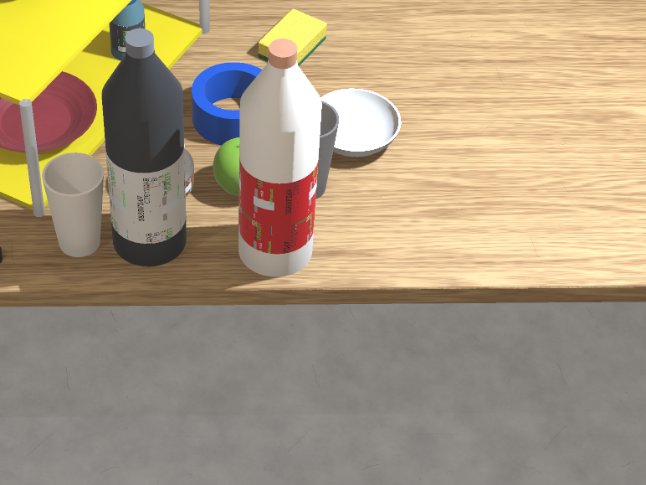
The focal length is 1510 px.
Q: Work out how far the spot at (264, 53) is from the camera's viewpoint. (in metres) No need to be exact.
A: 2 m
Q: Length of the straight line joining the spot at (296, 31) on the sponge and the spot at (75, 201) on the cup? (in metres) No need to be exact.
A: 0.5 m
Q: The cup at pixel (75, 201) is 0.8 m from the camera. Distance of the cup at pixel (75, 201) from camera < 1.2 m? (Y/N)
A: Y
